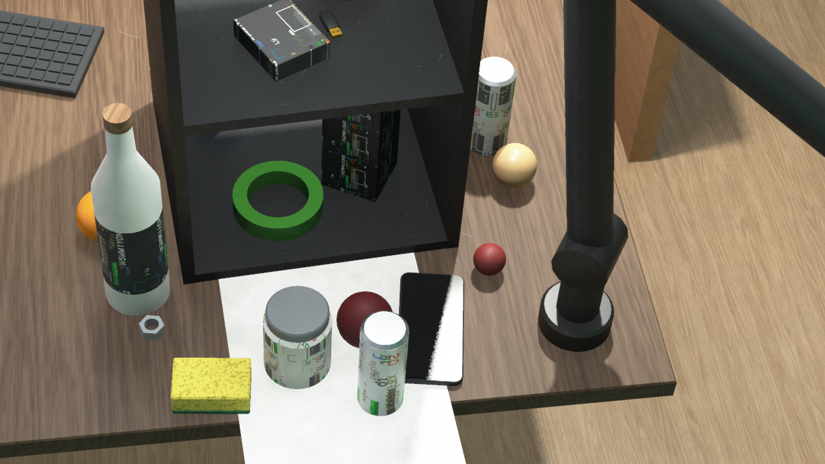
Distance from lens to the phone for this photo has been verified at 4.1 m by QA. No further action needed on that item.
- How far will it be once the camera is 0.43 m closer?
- It works out to 3.67 m.
